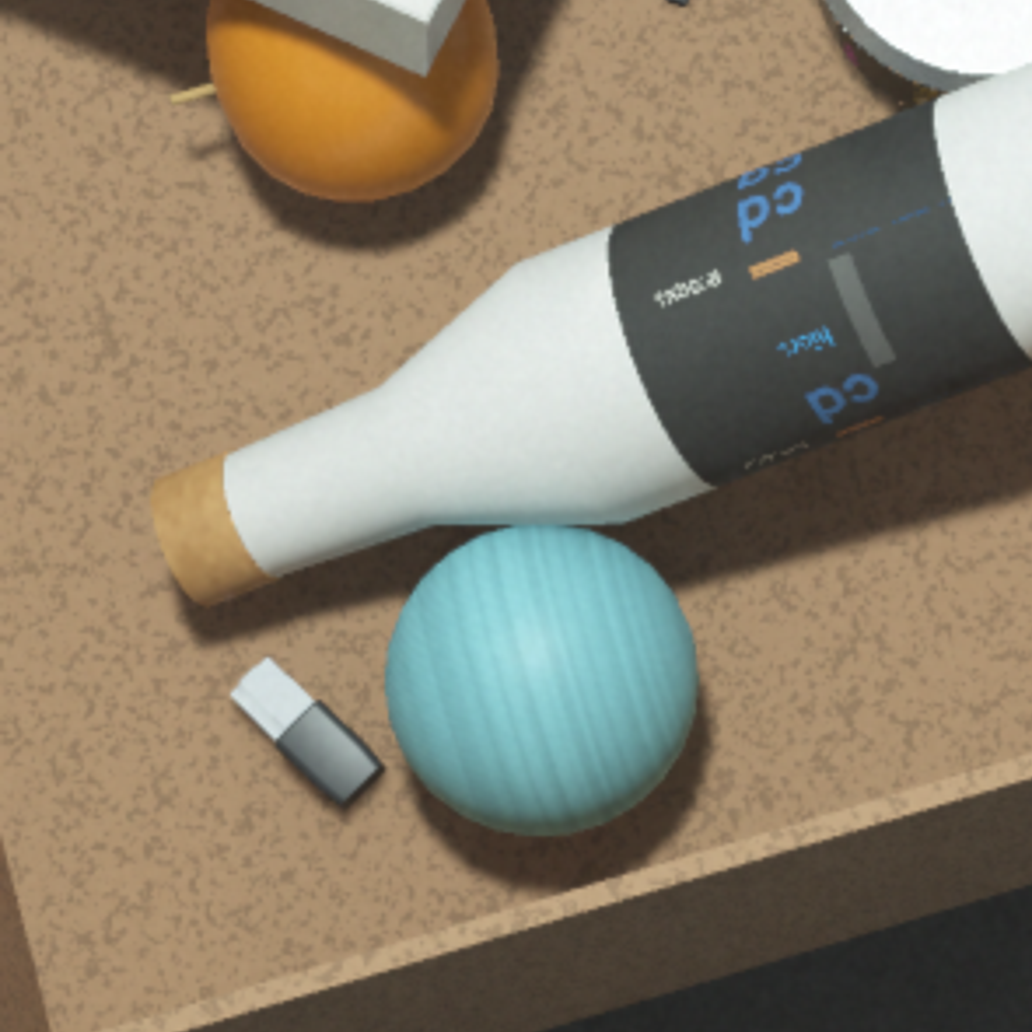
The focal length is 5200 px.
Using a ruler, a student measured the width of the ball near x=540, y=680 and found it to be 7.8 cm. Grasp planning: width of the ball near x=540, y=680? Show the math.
Actual size ~ 7.8 cm (as stated)
Answer: 7.8 cm
